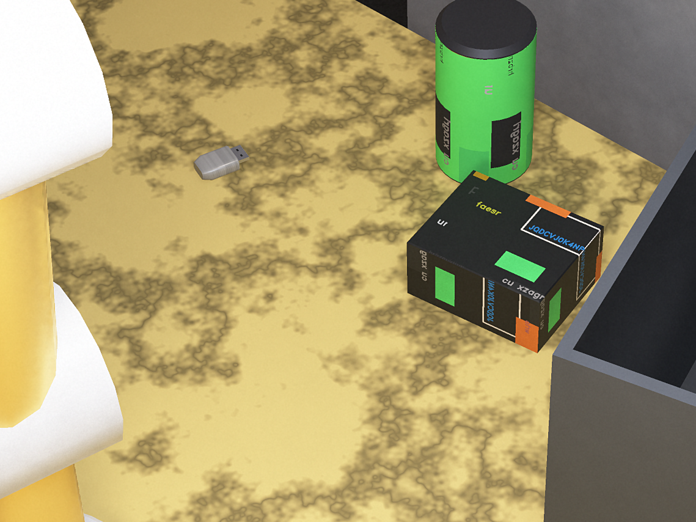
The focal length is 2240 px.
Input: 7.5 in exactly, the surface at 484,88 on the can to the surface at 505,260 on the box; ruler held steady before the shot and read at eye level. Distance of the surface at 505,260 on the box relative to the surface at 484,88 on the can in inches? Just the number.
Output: 7.5
